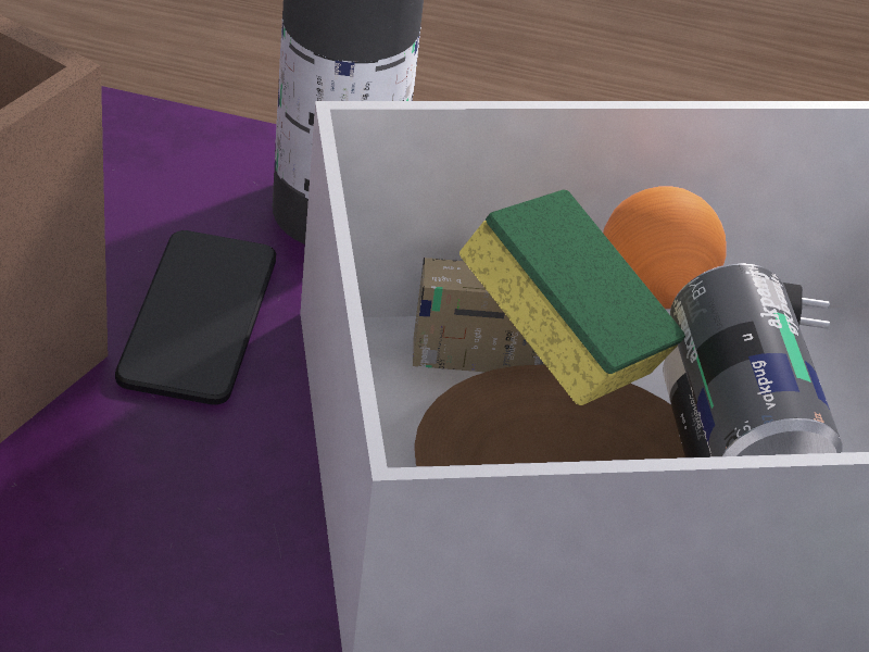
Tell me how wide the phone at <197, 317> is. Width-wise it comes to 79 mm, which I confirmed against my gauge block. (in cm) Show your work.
Real size: about 7.9 cm (given)
So the width is 7.9 cm.
